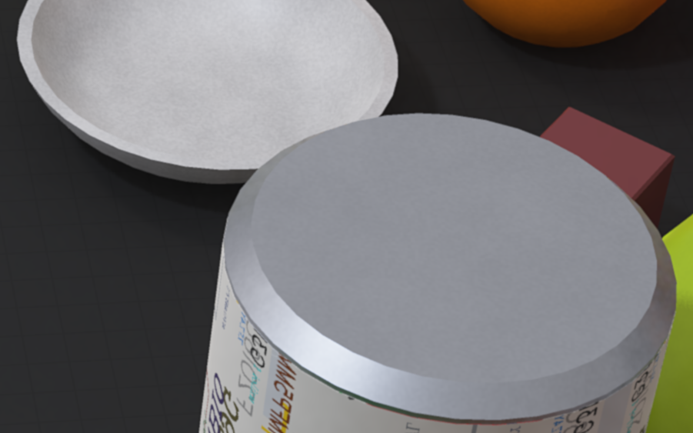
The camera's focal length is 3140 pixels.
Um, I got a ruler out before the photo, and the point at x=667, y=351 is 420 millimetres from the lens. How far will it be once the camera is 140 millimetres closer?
280 millimetres.

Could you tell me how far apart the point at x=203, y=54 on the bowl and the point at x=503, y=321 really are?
About 169 millimetres.

